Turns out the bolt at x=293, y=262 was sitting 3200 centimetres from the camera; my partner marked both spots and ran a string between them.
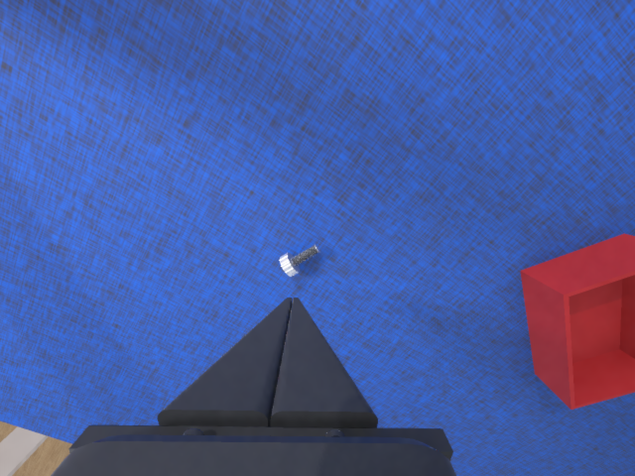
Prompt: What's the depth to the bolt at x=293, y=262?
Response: It looks closer to 18.6 centimetres, so I'd double-check that 3200 centimetres.

